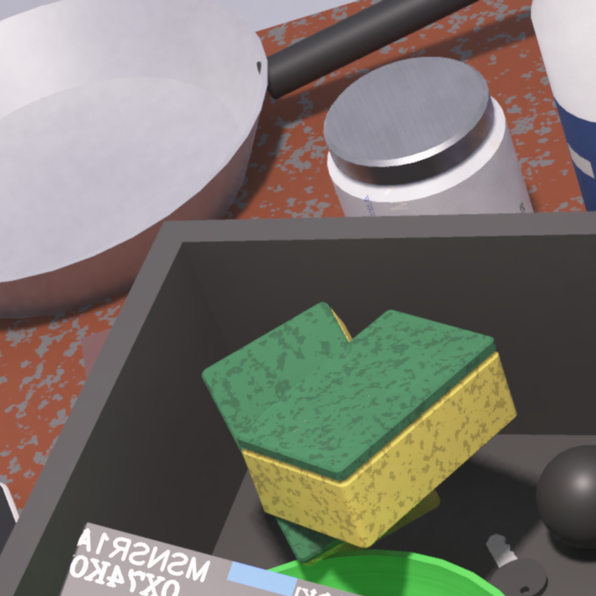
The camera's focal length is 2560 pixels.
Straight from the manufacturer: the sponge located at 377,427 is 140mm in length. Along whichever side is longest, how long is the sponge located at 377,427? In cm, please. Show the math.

Real size ~ 14.0 cm (your figure)
There's nothing to calculate: the length is 14.0 cm.
